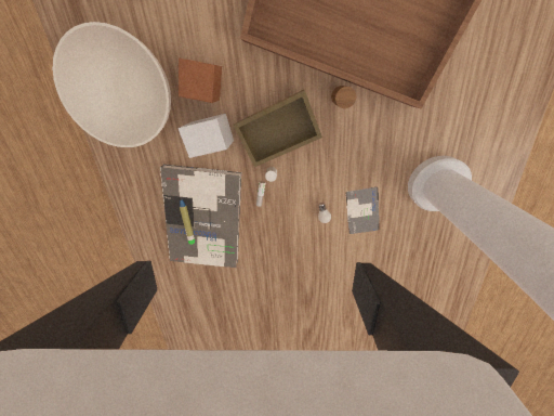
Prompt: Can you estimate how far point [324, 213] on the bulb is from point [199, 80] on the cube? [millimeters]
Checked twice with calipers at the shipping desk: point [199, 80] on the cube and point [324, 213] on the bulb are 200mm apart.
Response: 200mm

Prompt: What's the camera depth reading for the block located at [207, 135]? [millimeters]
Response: ~260mm

